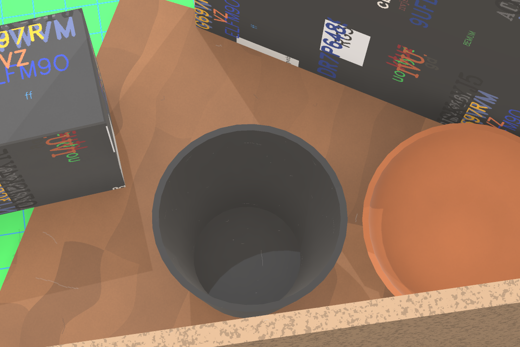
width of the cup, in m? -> 0.084 m.
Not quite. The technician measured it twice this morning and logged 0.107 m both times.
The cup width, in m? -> 0.107 m.
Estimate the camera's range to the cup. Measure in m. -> 0.688 m.
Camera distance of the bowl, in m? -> 0.688 m.
